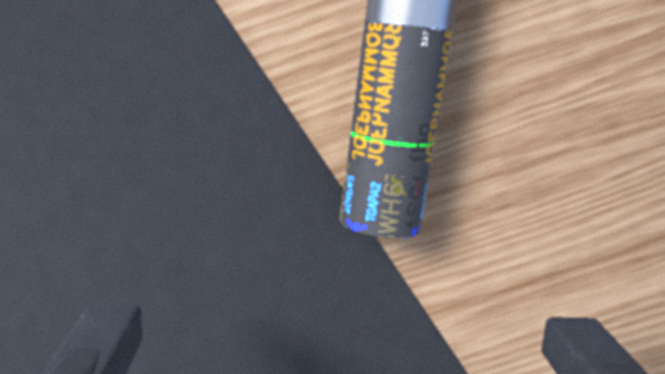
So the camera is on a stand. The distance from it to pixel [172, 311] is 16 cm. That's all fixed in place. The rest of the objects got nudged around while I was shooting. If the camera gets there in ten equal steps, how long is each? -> 1.6 cm
